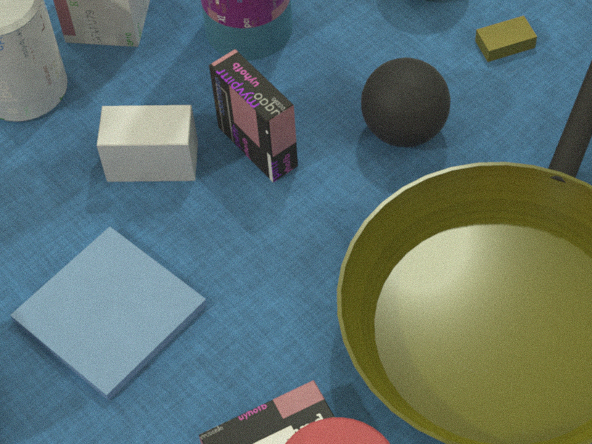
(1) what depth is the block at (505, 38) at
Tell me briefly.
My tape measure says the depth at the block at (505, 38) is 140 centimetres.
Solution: The depth of the block at (505, 38) is 140 centimetres.
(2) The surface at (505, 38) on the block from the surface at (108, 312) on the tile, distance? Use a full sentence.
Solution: Measured point to point, the surface at (505, 38) on the block and the surface at (108, 312) on the tile are 54.1 centimetres apart.
